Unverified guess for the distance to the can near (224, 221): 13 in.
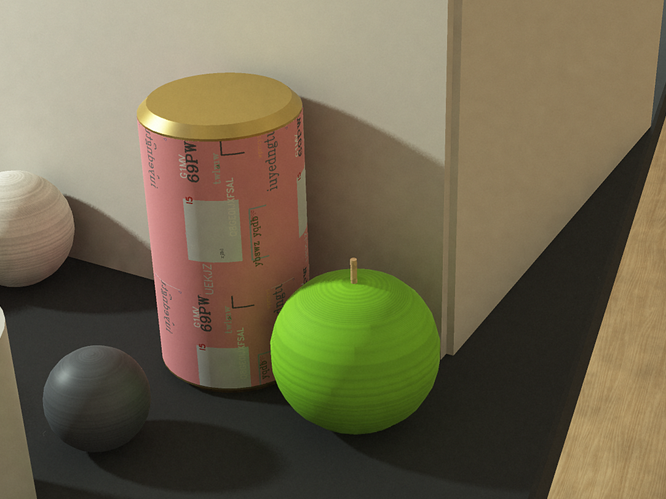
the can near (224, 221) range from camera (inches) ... 18.8
